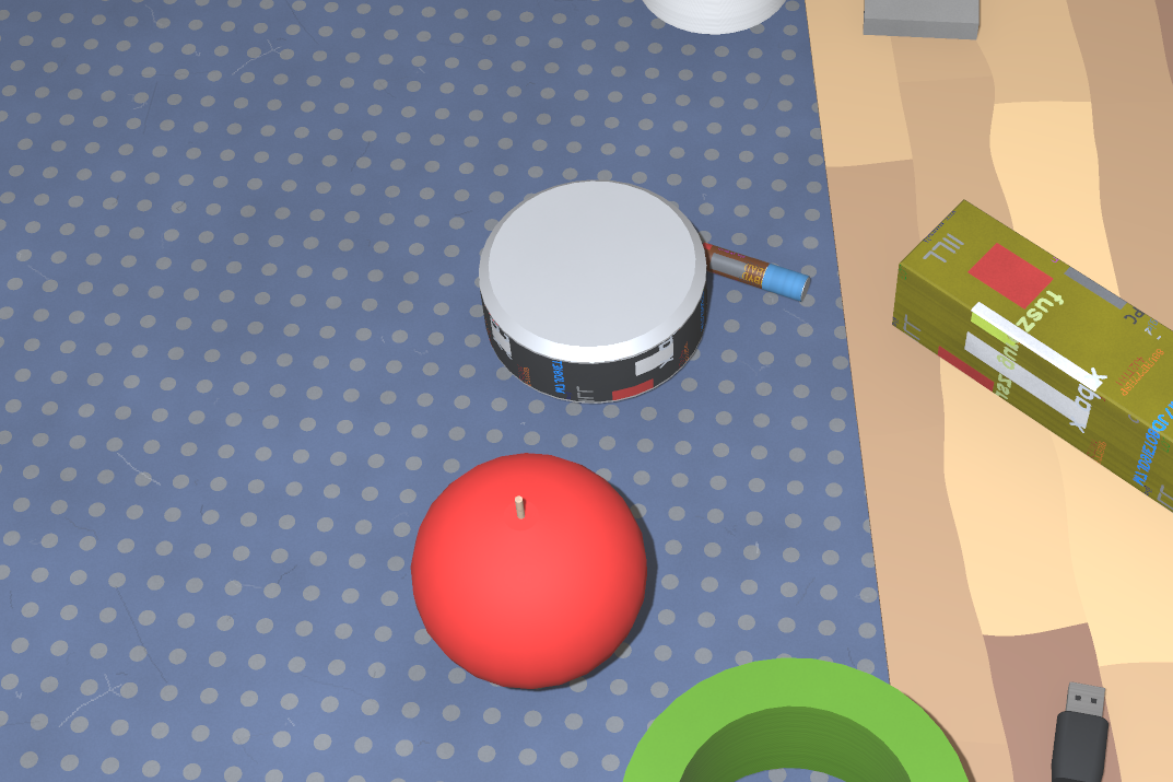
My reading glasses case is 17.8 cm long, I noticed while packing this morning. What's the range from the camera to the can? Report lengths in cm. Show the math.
Physical span ≈ 8.3 cm
Edges: (480, 291), (706, 291)
Span in the image = 706 − 480 = 226 px
Focal length ≈ 2140 px
Distance from the camera = focal length × physical span ÷ span in the image = 2140 × 8.3 ÷ 226 = 78.6 cm
